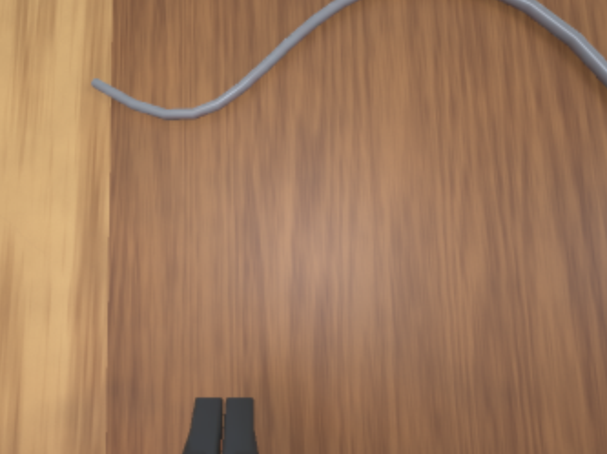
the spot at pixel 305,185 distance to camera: 19cm.
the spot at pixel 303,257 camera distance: 18.4cm.
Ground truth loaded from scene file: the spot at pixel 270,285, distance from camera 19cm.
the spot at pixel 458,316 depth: 18.6cm.
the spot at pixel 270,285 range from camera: 19cm.
